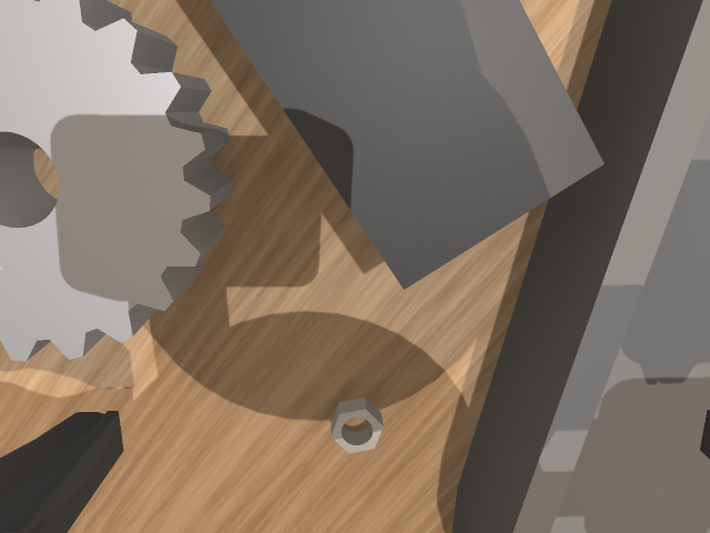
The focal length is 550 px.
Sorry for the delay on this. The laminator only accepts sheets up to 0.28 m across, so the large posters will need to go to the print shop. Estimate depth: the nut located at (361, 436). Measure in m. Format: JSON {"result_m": 0.119}
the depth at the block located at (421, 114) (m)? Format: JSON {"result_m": 0.077}
